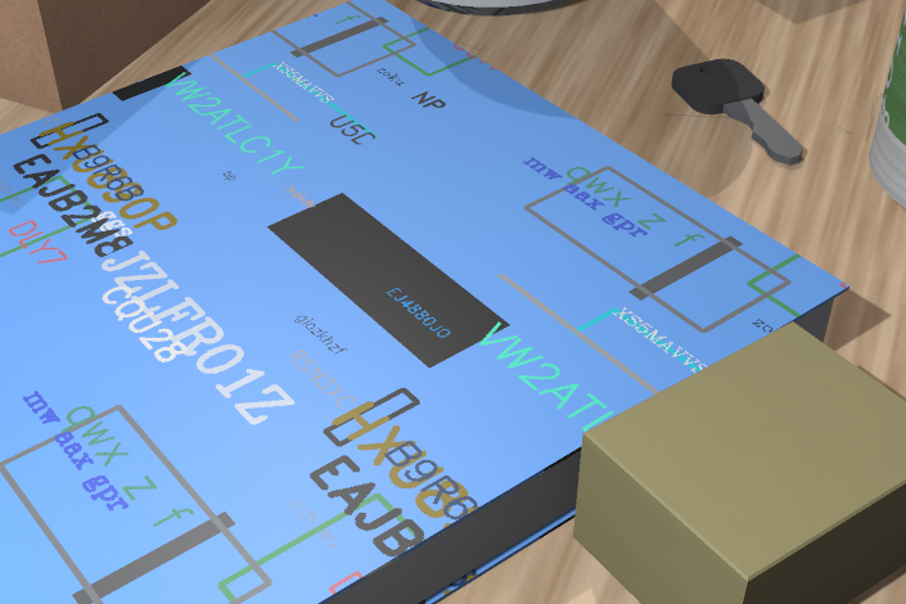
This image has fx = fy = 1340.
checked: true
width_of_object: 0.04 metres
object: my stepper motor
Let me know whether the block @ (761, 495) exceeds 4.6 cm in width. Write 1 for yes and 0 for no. 1
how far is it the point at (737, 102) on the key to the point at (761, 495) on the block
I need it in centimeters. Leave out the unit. 16.8
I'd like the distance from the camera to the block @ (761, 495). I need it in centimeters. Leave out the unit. 22.2
